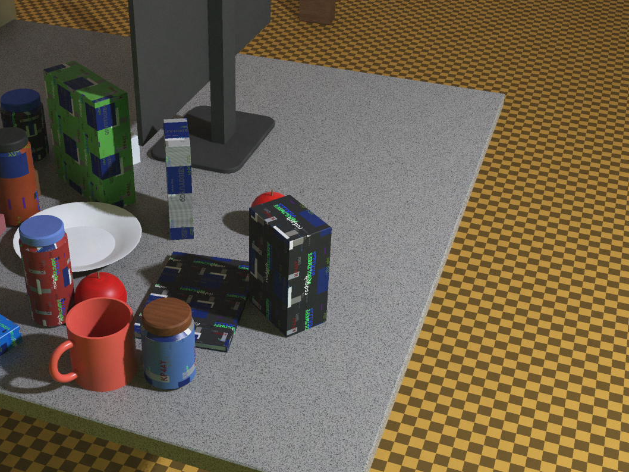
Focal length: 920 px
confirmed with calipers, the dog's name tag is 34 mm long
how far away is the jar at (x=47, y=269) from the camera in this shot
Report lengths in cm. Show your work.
True span ≈ 15.1 cm
Edge pixels: (39, 215), (57, 325)
Apparent span = √((57 - 39)² + (325 - 215)²) = 111 px
Distance = focal length · true span / apparent span = 920 · 15.1 / 111 = 125.2 cm
